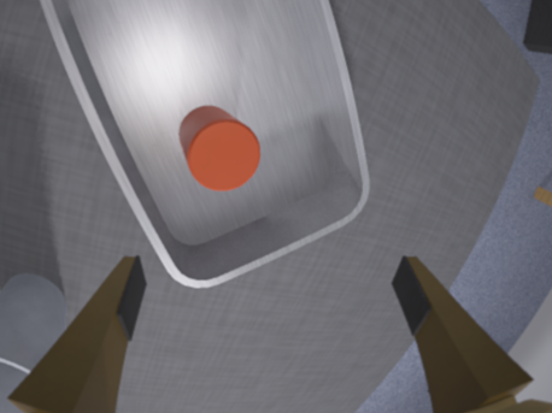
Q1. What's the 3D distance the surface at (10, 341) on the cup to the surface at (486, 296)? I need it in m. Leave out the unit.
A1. 2.68

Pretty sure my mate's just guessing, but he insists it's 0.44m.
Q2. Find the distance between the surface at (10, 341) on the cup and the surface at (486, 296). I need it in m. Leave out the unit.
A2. 2.68

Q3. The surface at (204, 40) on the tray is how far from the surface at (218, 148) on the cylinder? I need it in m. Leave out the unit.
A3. 0.076

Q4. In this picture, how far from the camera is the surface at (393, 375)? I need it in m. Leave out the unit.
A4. 2.012

